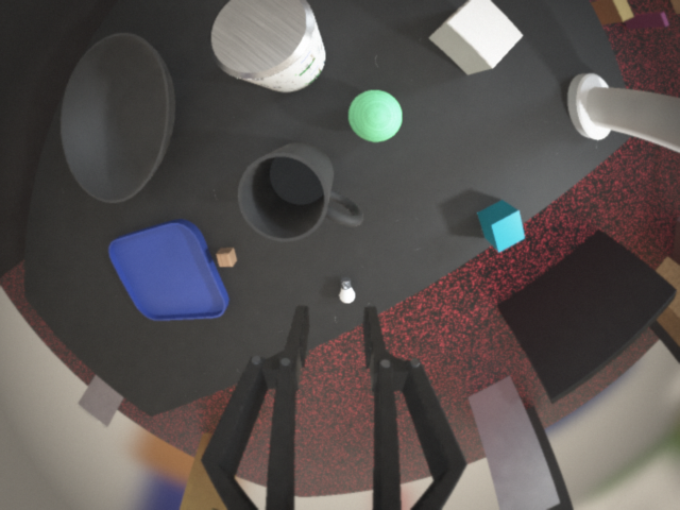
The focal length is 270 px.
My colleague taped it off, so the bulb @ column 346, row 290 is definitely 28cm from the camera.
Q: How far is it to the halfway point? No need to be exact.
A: That comes to 14cm.
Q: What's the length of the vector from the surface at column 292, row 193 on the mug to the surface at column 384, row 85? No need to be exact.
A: I get 13cm.
